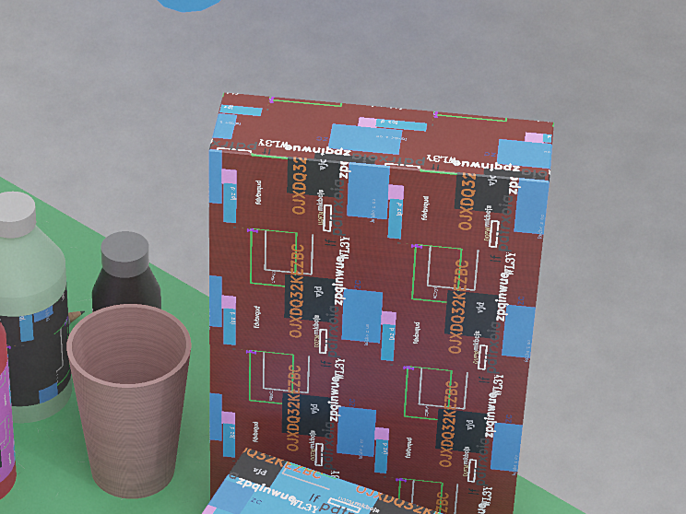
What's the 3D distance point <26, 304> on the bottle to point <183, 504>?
approximately 0.5 ft

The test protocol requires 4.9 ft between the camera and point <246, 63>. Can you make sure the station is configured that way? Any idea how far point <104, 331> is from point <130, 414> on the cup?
approximately 0.2 ft

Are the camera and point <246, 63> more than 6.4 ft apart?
yes

